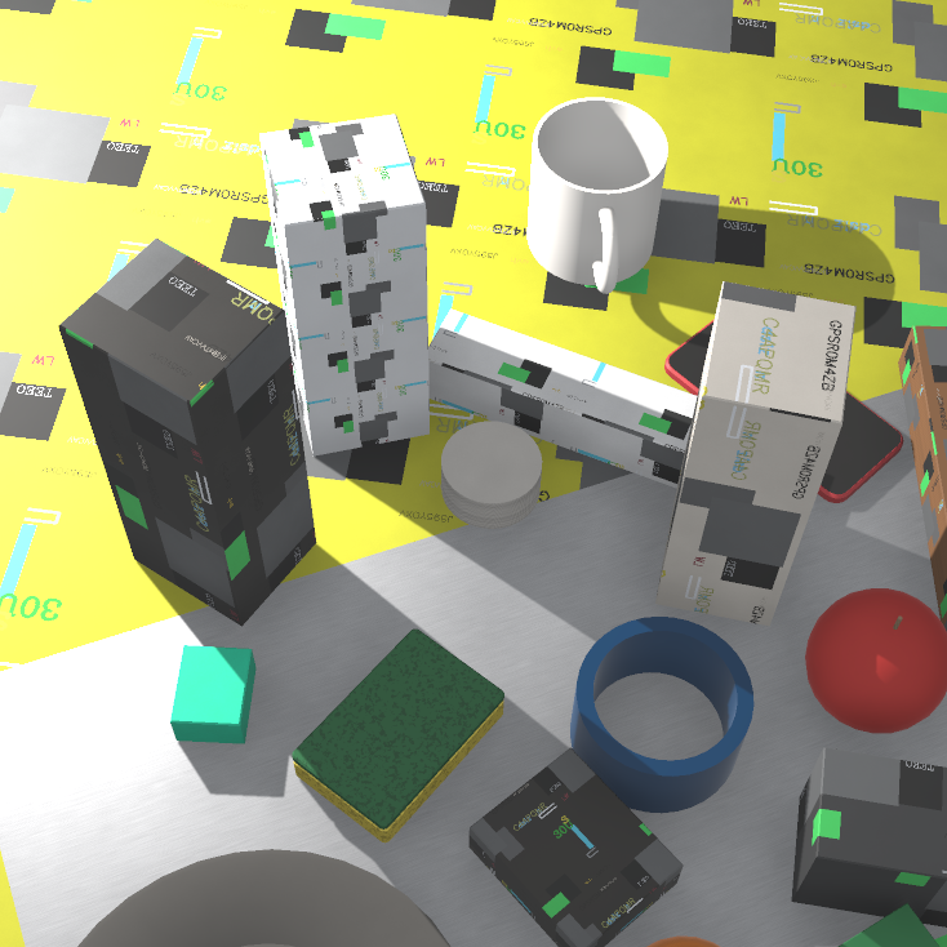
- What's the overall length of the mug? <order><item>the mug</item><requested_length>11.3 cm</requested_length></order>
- 11.8 cm
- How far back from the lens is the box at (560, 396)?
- 91.6 cm
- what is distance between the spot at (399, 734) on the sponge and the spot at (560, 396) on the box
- 23.4 cm
